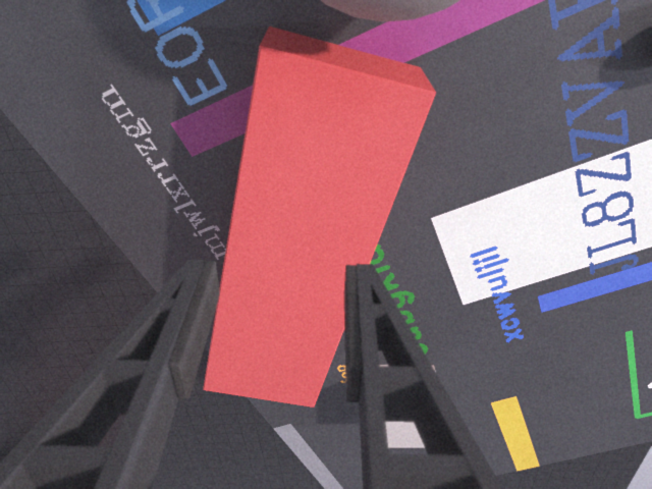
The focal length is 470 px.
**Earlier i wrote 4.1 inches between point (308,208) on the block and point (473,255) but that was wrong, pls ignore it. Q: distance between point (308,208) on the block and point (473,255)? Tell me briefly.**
About 3.6 inches, straight-line.

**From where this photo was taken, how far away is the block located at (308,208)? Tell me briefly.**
I'd say 6.6 inches.

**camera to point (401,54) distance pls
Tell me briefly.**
The camera is 6.5 inches from point (401,54).

